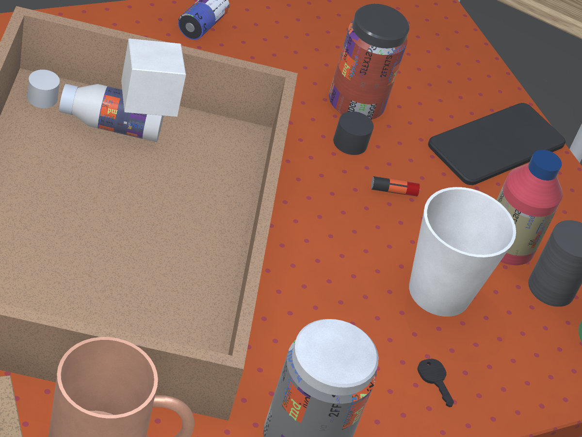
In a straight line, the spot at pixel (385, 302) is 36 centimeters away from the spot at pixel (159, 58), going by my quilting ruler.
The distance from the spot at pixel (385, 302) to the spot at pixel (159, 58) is 36 centimeters.
